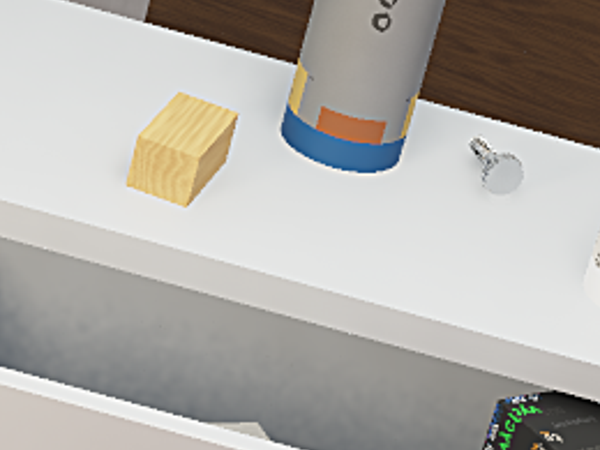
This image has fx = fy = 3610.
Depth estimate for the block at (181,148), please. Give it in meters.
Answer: Approximately 1.53 metres.
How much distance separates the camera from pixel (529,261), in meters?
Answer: It's 1.57 metres away.
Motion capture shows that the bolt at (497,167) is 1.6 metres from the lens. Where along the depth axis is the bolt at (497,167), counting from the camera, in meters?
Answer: I'll go with the given 1.6 metres.
